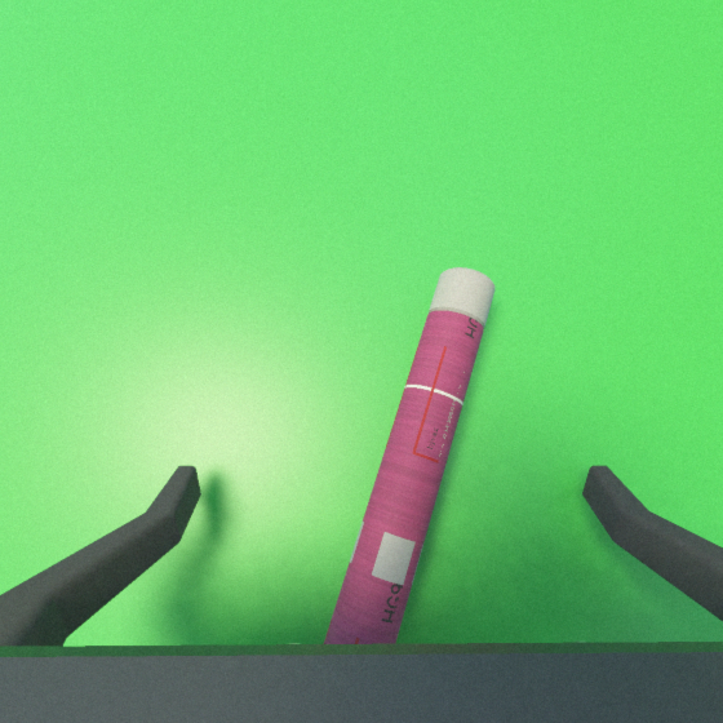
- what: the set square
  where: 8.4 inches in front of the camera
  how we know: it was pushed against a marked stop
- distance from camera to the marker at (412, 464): 4.3 inches
